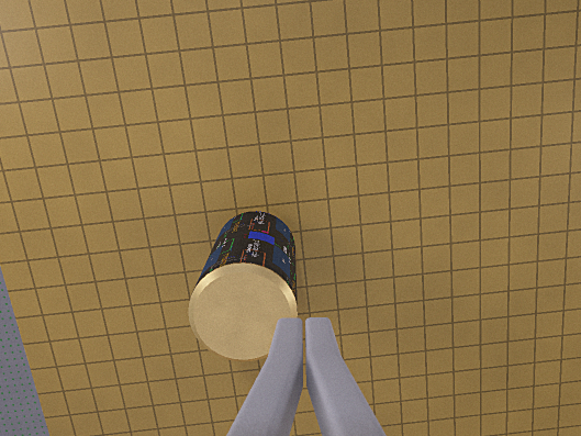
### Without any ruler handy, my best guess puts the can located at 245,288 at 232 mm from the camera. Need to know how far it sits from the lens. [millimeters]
282

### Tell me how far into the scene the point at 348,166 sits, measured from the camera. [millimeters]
384

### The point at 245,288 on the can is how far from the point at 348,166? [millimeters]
152

